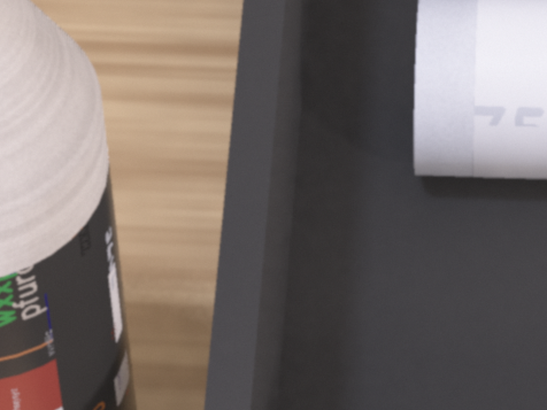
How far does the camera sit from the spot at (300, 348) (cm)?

88.6 cm

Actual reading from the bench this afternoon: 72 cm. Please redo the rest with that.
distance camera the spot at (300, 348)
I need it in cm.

72 cm

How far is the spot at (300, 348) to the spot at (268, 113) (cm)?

6 cm

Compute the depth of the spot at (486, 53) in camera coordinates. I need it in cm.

72 cm

